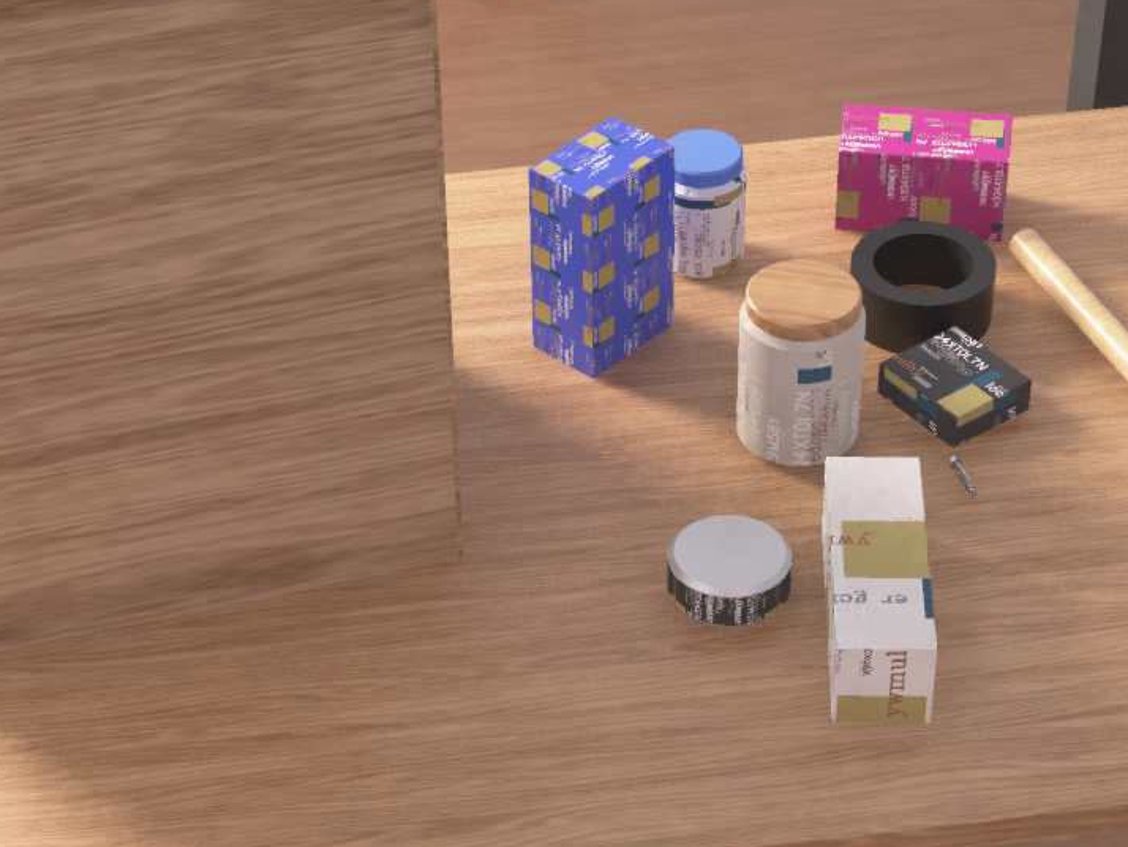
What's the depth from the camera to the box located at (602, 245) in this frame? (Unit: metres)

2.17 m.

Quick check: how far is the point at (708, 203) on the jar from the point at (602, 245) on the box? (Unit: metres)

0.15 m.

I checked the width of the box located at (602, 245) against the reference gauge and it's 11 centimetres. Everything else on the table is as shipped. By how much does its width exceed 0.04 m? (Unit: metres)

0.07 m.

